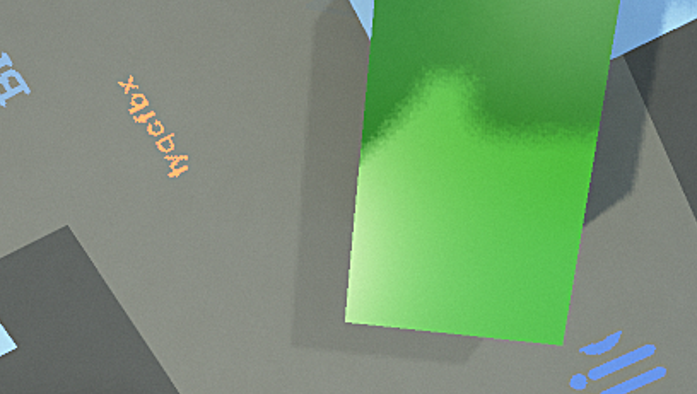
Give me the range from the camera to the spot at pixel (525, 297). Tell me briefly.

194 millimeters, roughly.

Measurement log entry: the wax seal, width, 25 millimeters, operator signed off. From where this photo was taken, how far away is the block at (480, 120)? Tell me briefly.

It's roughly 184 millimeters from the lens.

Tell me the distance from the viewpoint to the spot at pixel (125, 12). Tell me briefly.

Roughly 252 millimeters.

